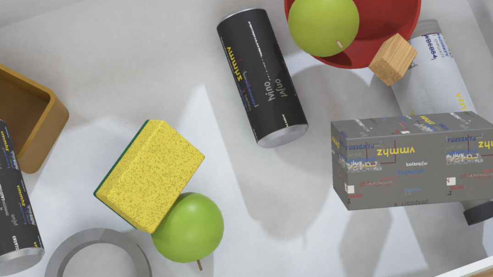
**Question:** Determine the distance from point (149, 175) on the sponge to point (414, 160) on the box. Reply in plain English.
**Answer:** The straight-line distance between point (149, 175) on the sponge and point (414, 160) on the box is 23.6 cm.

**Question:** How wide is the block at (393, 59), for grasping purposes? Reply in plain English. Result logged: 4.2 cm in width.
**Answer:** The block at (393, 59) has a width of 4.2 cm.

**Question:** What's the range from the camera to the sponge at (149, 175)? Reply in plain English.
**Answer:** The range from the camera to the sponge at (149, 175) is 88.2 cm.

